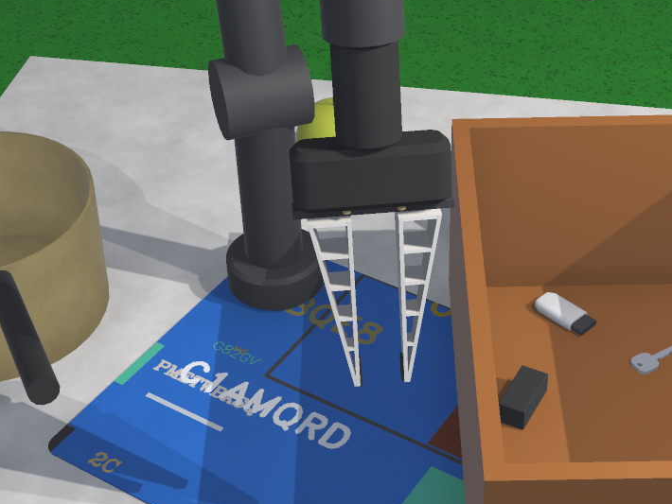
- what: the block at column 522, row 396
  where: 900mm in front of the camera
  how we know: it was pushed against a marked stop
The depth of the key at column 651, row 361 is 941mm.
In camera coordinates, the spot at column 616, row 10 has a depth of 2679mm.
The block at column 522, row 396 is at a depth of 900mm.
